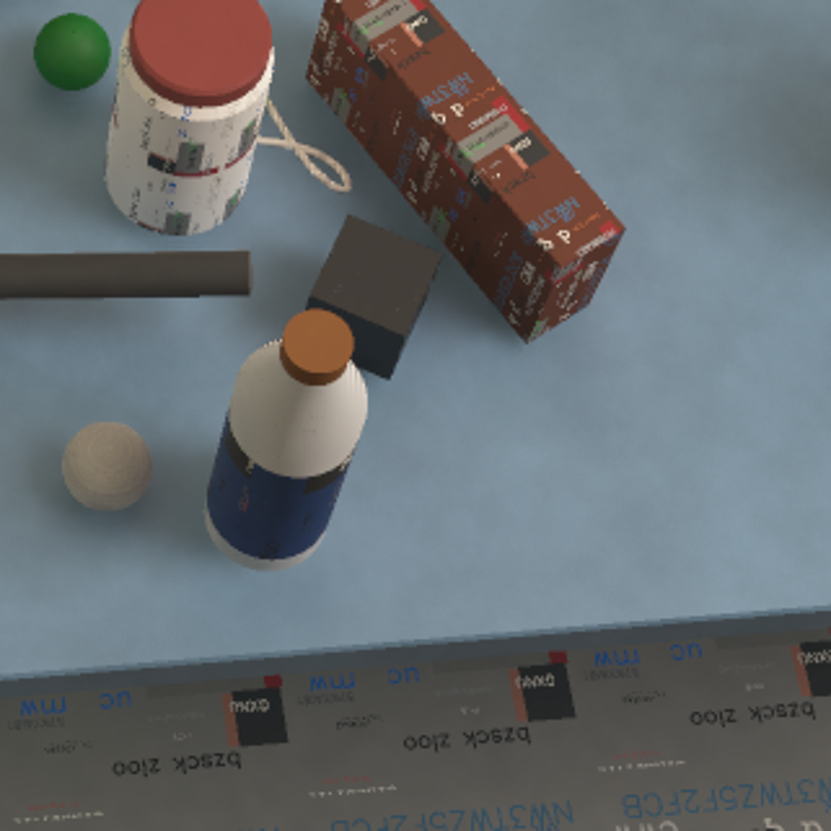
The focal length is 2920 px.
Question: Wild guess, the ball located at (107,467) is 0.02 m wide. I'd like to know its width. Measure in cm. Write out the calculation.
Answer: Distance ≈ 137.4 cm
Opposite edges: (76, 436), (138, 498)
Span in pixels = √((138 − 76)² + (498 − 436)²) = 88 px
Real span = distance × span in pixels / focal length = 137.4 × 88 / 2920 = 4.1 cm
